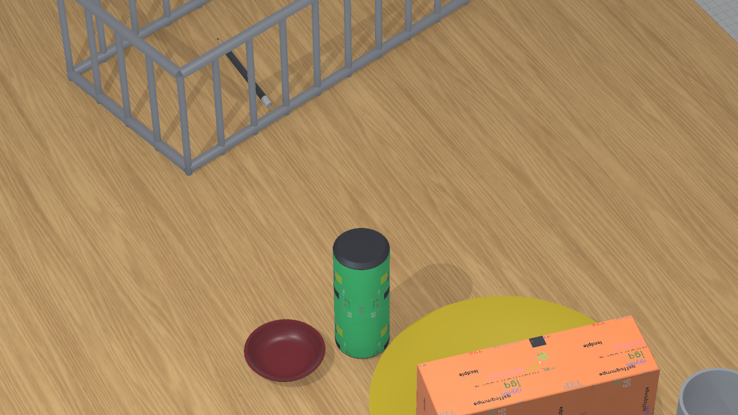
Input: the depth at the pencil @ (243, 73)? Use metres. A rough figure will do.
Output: Roughly 2.3 meters.
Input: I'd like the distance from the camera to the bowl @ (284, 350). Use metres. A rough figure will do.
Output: Roughly 2 meters.
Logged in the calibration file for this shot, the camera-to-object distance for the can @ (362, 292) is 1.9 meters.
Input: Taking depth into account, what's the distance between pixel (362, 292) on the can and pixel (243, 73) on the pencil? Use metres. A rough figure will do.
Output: Roughly 0.4 meters.
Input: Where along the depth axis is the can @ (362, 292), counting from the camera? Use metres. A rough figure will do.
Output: 1.9 meters.
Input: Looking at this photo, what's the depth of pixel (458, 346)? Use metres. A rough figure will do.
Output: Roughly 2 meters.
